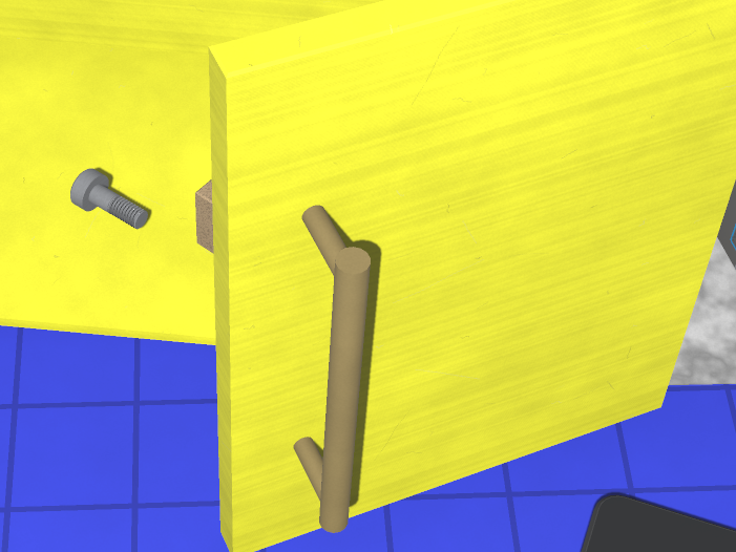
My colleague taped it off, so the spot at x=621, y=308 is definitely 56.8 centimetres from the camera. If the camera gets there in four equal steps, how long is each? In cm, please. 14.2
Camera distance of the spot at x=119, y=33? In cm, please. 73.4
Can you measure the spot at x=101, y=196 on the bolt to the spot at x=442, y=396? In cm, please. 18.3
